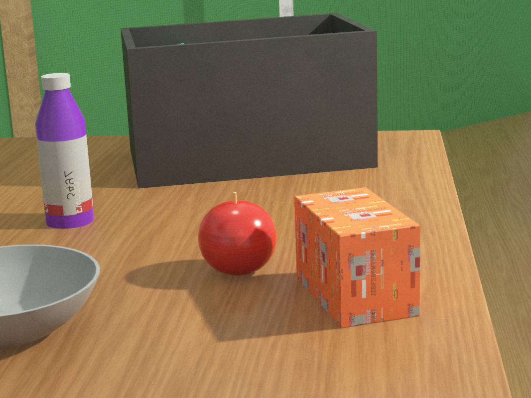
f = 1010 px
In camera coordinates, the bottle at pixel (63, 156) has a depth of 107.2 cm.
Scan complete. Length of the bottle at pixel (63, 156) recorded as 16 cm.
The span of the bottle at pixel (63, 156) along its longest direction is 16 cm.
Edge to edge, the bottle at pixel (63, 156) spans 5 cm.
